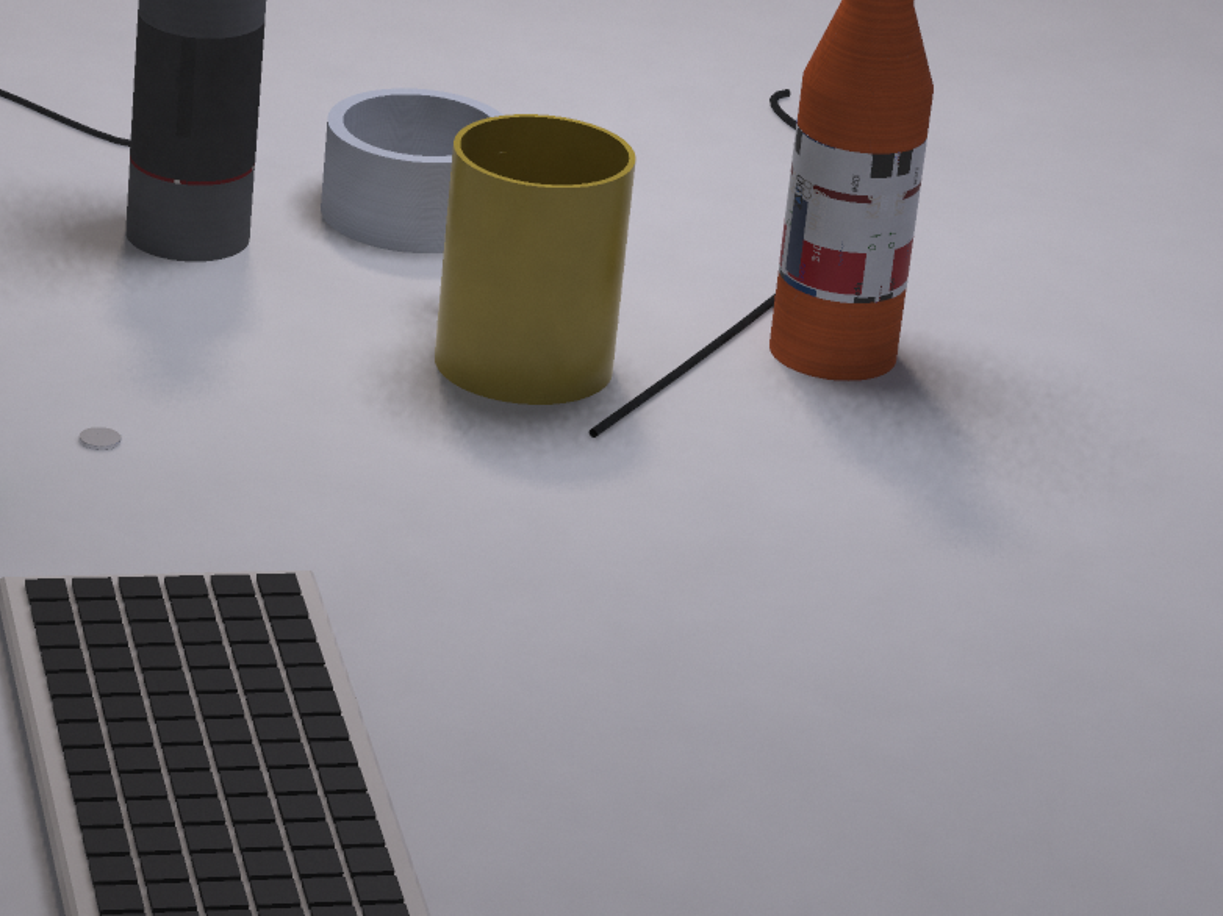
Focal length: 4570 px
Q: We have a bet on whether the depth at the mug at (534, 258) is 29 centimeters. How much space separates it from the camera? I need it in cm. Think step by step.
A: True span: about 13.5 cm
Edges: (518, 402), (548, 116)
Span in the image = sqrt((548 - 518)^2 + (402 - 116)^2) = 288 px
Distance from the camera = focal length * true span / span in the image = 4570 * 13.5 / 288 = 214.2 cm
